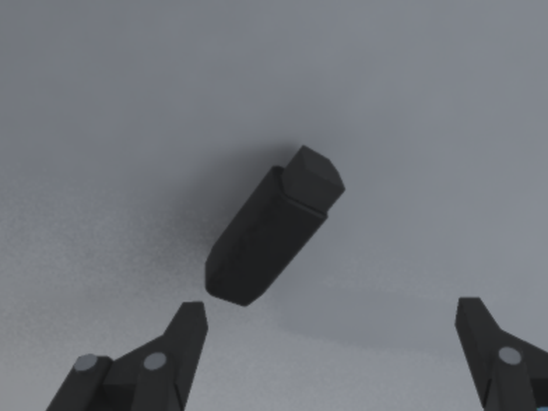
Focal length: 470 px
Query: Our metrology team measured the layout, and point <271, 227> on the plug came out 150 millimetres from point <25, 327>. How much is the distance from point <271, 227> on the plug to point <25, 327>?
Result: 150 millimetres
